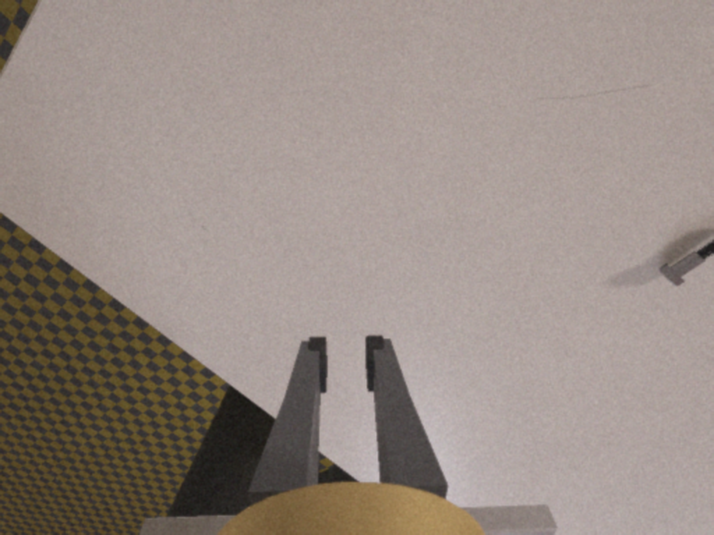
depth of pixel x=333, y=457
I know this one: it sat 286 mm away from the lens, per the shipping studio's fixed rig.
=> 286 mm.
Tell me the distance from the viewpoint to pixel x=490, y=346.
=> 221 mm.
